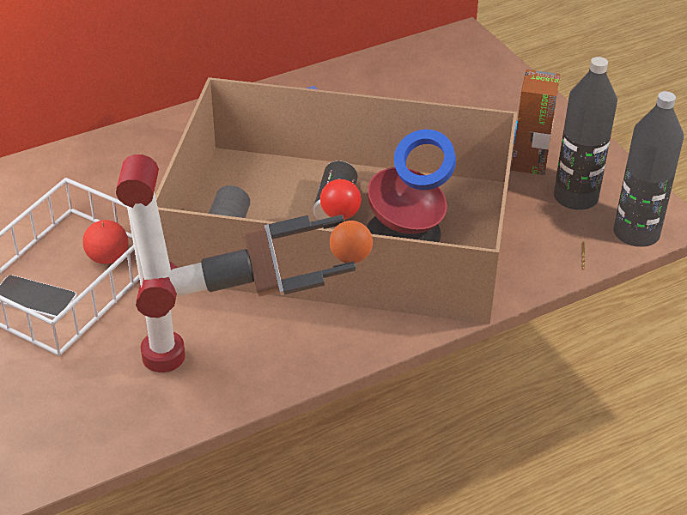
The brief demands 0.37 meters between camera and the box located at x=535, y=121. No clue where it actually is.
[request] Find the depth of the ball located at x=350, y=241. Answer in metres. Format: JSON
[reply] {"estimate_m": 1.93}
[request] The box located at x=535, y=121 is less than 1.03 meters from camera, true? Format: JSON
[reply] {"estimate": false}
